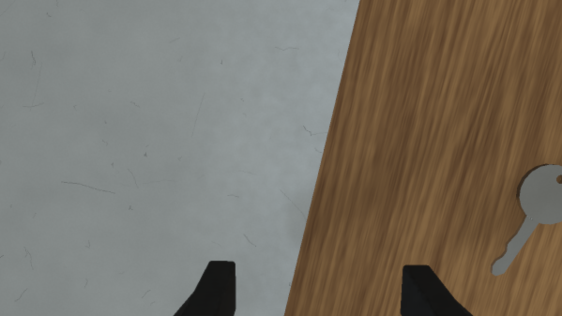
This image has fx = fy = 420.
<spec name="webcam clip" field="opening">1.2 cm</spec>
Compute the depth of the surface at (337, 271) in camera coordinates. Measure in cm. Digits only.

19.5

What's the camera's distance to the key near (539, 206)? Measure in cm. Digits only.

18.6

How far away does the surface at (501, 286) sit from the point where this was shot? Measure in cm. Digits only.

19.4

